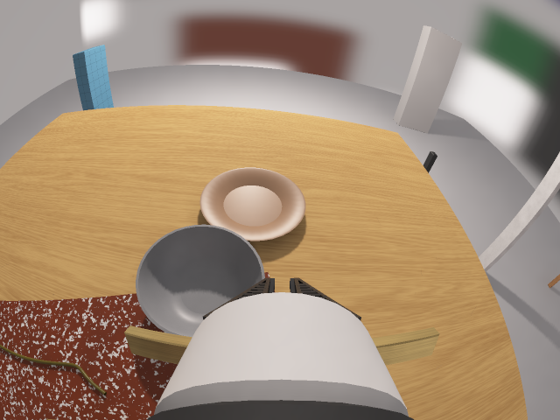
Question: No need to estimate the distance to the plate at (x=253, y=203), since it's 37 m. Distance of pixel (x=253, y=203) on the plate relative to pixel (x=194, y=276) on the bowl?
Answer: ~14.9 cm

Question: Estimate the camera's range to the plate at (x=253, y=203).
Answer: About 37.3 cm, going by the photo. Is 37 m a typo?

